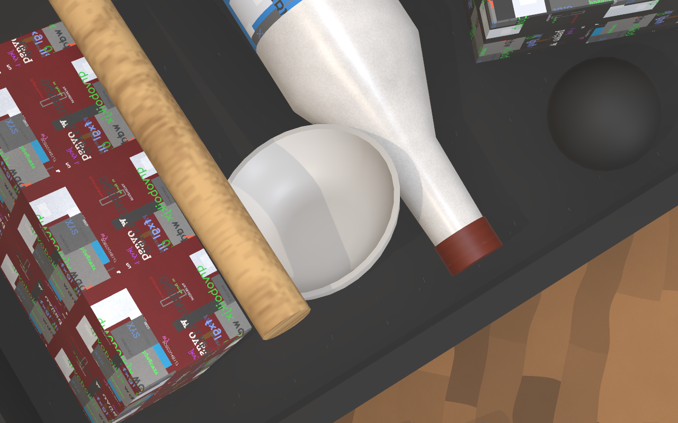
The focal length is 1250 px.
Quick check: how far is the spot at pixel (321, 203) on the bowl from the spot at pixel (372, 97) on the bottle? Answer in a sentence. In the real scene, the spot at pixel (321, 203) on the bowl and the spot at pixel (372, 97) on the bottle are separated by 61 mm, point to point.
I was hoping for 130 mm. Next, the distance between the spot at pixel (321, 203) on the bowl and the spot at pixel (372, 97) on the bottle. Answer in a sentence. The segment joining the spot at pixel (321, 203) on the bowl and the spot at pixel (372, 97) on the bottle has a length of 61 mm.
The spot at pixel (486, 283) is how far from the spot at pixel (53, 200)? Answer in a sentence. A straight line from the spot at pixel (53, 200) to the spot at pixel (486, 283) would be 233 mm long.
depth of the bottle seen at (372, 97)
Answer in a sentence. The camera is separated from the bottle seen at (372, 97) by 608 mm.
